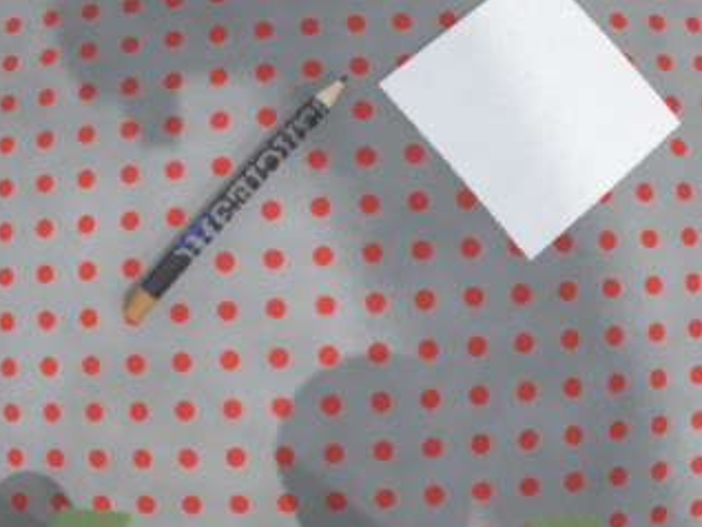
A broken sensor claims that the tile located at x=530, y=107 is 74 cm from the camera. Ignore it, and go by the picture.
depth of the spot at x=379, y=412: 26.5 cm.
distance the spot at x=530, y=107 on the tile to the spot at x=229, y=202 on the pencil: 12.6 cm.
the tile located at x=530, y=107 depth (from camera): 27.4 cm.
